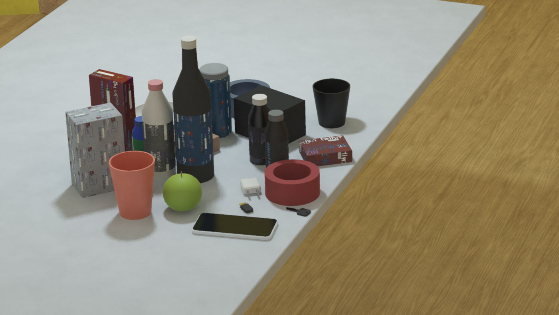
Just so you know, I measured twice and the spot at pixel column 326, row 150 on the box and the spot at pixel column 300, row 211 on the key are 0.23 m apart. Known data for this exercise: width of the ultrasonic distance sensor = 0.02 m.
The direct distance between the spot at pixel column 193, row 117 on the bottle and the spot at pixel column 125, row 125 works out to 0.22 m.
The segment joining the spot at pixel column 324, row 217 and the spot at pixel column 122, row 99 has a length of 1.42 m.
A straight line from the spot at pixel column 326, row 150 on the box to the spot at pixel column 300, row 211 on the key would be 0.23 m long.
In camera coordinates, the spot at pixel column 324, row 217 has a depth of 4.92 m.
